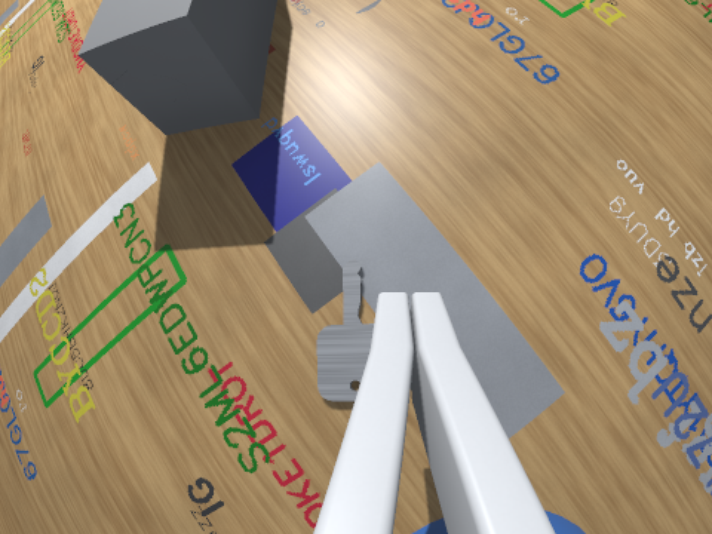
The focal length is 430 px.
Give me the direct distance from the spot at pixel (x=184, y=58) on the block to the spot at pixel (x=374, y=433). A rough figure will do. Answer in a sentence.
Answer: The vector from the spot at pixel (x=184, y=58) on the block to the spot at pixel (x=374, y=433) has a length of 15 cm.
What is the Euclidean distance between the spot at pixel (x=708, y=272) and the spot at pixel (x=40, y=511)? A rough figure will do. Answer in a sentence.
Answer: The straight-line distance between the spot at pixel (x=708, y=272) and the spot at pixel (x=40, y=511) is 35 cm.
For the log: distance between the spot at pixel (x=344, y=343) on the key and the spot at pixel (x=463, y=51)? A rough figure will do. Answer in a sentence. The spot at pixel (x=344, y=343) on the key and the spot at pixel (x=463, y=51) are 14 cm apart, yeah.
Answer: A straight line from the spot at pixel (x=344, y=343) on the key to the spot at pixel (x=463, y=51) would be 14 cm long.
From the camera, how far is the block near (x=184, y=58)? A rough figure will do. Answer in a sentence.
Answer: In camera coordinates, the block near (x=184, y=58) has a depth of 14 cm.
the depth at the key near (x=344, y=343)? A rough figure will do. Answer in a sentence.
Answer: In camera coordinates, the key near (x=344, y=343) has a depth of 15 cm.
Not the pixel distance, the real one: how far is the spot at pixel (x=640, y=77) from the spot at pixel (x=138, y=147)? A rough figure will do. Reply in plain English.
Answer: Straight-line distance, the spot at pixel (x=640, y=77) to the spot at pixel (x=138, y=147): 25 cm.
